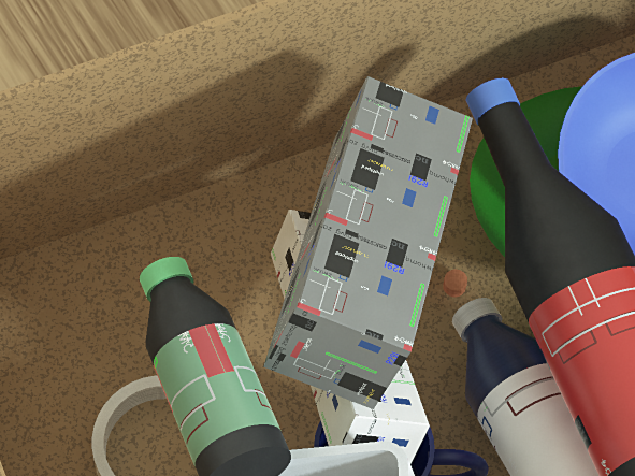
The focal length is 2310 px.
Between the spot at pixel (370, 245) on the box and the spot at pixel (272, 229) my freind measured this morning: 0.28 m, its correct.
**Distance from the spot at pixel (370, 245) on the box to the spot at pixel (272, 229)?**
0.28 m

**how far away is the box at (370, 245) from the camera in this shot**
Approx. 1.52 m

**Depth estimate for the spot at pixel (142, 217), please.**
Approx. 1.8 m

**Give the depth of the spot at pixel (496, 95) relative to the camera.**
Approx. 1.65 m

